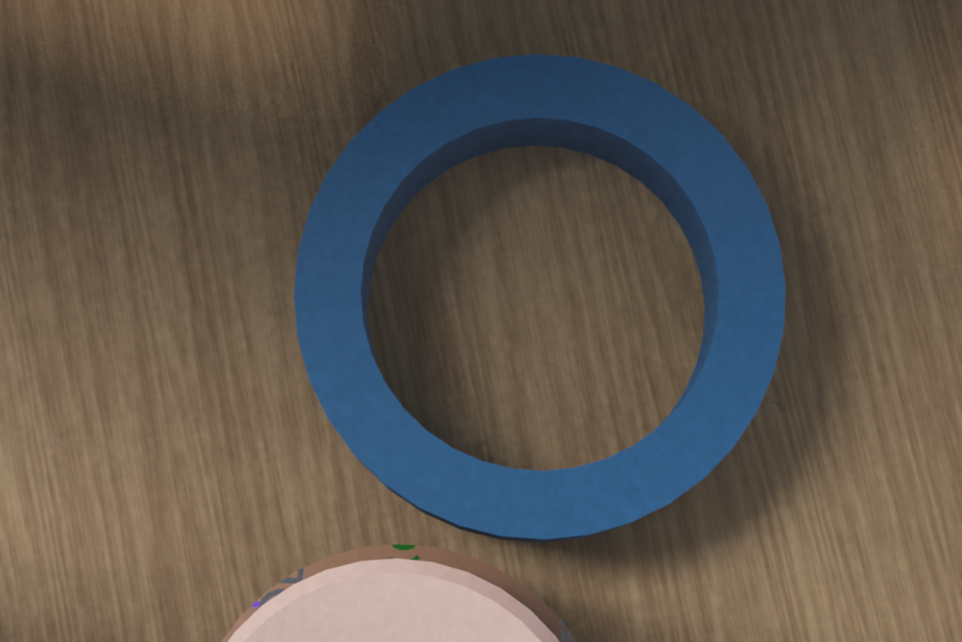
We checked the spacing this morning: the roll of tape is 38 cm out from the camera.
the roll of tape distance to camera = 38 cm
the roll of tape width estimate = 10.4 cm
